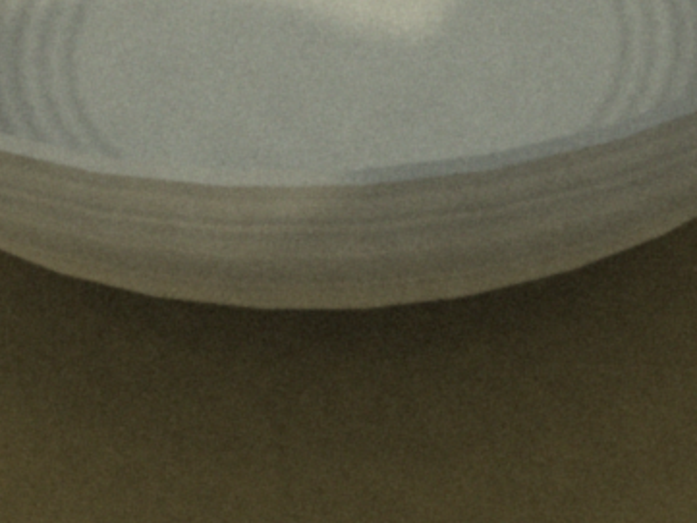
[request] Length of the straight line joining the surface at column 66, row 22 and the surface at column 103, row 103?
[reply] Just about 1.9 cm.
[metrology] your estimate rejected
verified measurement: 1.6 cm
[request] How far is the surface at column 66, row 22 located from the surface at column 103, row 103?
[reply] 1.6 cm, going by the figure you gave.
